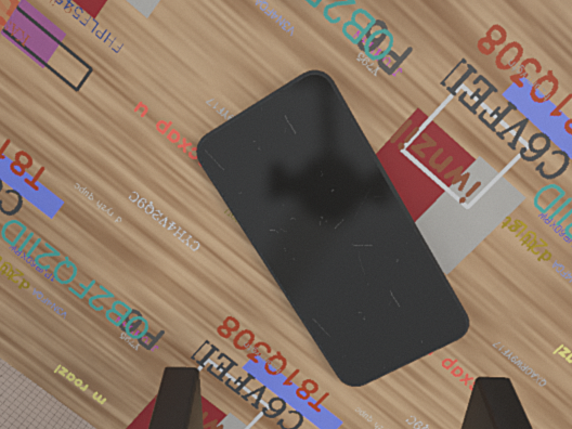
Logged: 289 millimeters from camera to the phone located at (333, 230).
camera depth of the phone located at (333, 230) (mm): 289
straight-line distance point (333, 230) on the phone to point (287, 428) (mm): 133
